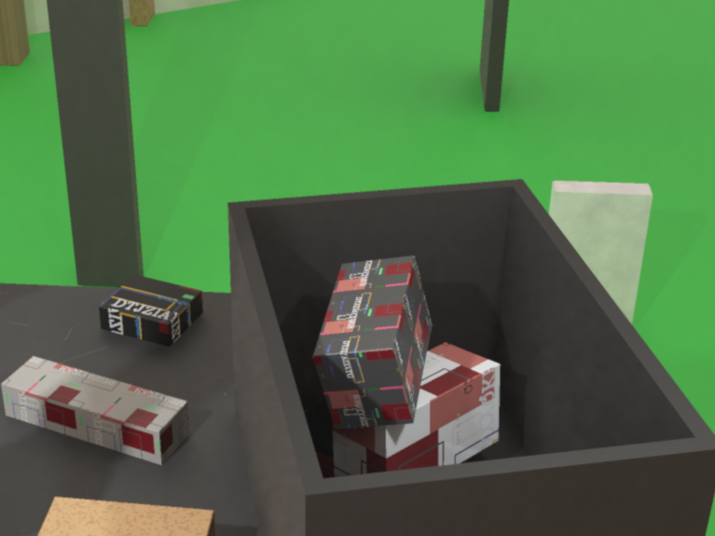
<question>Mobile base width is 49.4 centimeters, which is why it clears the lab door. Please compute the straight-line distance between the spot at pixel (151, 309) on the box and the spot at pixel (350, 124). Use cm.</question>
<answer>roughly 235.6 centimeters</answer>
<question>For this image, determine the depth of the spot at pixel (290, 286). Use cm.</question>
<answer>roughly 107.1 centimeters</answer>
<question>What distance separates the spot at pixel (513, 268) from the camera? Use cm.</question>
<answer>roughly 108.6 centimeters</answer>
